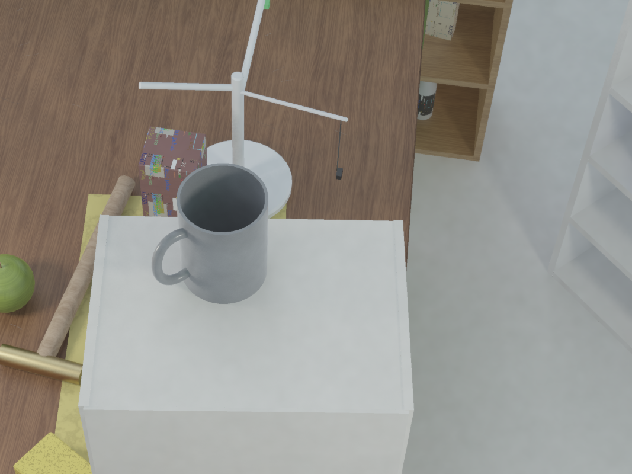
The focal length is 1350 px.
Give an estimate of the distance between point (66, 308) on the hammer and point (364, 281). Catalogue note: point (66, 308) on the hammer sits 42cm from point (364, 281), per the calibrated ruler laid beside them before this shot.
The stated value is 42cm.
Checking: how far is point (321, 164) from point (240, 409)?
It comes to 57cm.
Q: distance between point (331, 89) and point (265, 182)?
It comes to 16cm.
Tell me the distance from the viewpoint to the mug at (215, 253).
93cm.
